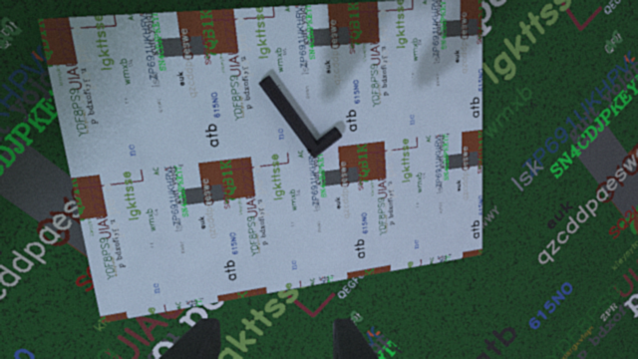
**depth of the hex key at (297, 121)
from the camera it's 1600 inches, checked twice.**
I think there's been a mix-up: it looks like 7.8 inches, not 1600 inches.

